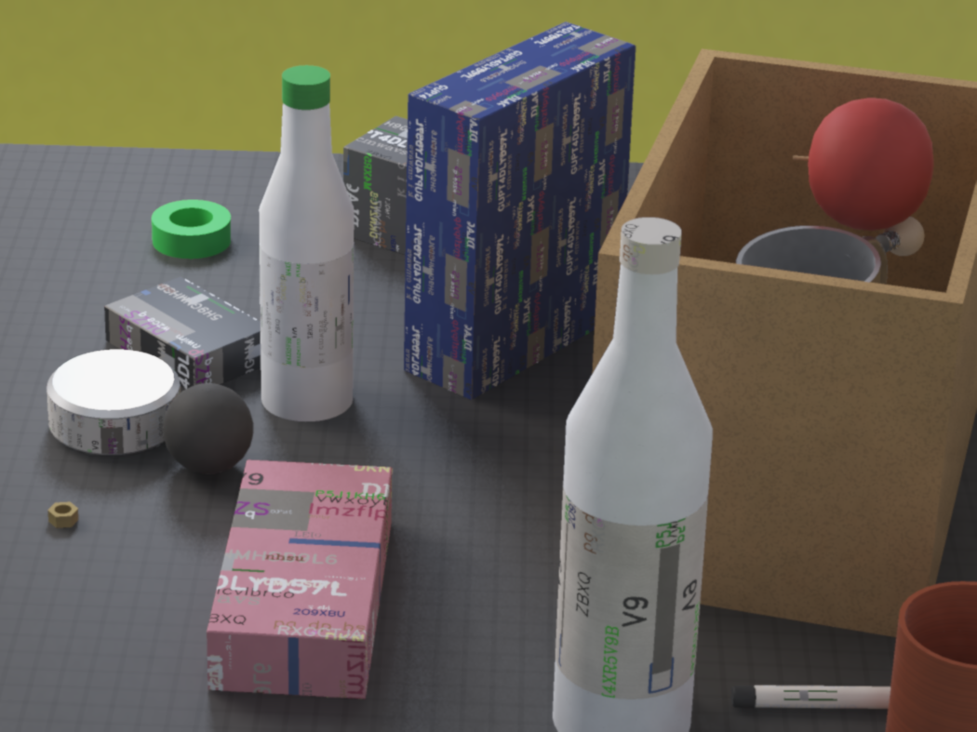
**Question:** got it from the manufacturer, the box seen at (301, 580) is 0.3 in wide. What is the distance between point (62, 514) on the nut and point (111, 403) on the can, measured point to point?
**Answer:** 0.3 feet.

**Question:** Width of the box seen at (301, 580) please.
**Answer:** It looks closer to 0.3 feet, so I'd double-check that 0.3 in.

